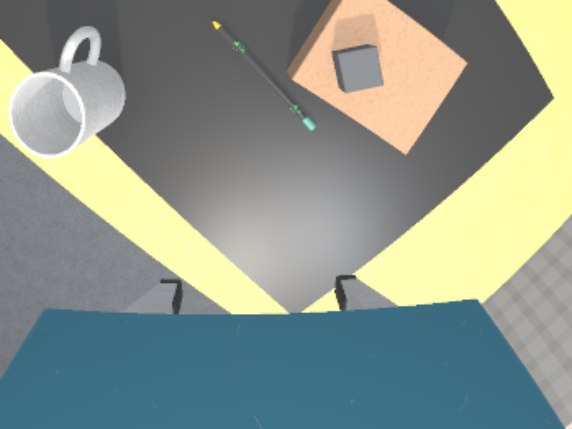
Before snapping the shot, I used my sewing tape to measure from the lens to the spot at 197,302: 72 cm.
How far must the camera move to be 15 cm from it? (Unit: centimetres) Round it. That comes to 57 cm.
